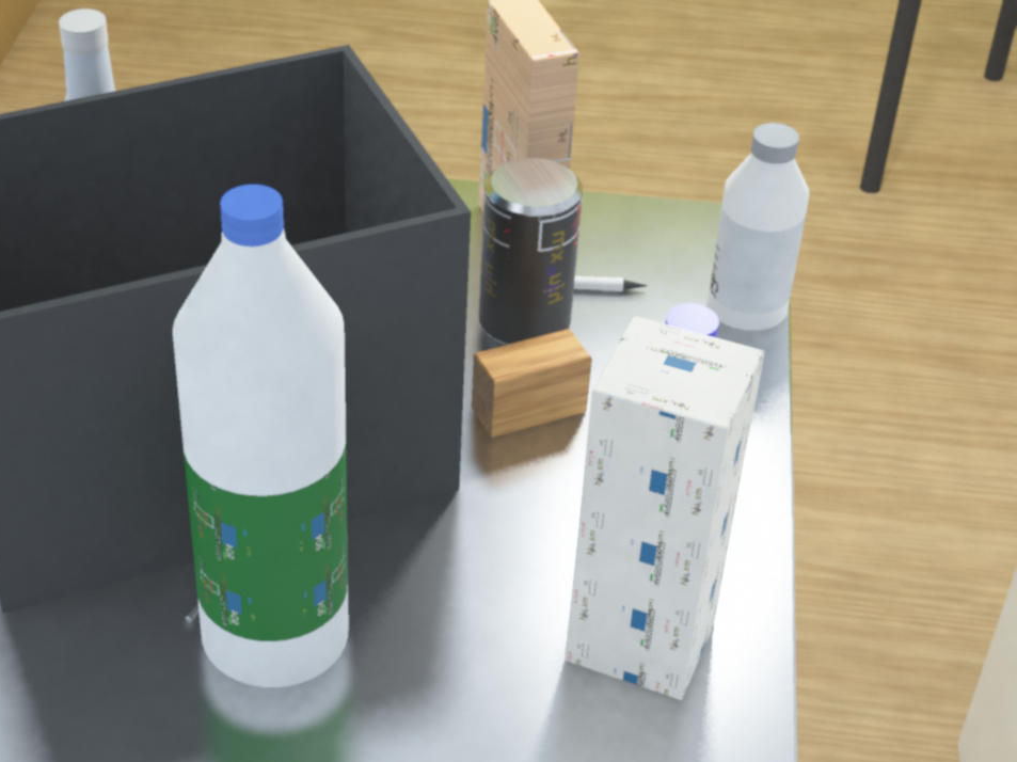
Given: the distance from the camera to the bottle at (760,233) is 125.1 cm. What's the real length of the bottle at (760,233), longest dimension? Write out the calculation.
Depth: about 125.1 cm (your figure)
Edge pixels: (745, 328), (777, 124)
Apparent size = sqrt((777 - 745)^2 + (328 - 124)^2) = 206 px
Focal length: about 1810 px
Physical size = depth * apparent size / focal length = 125.1 * 206 / 1810 = 14.2 cm
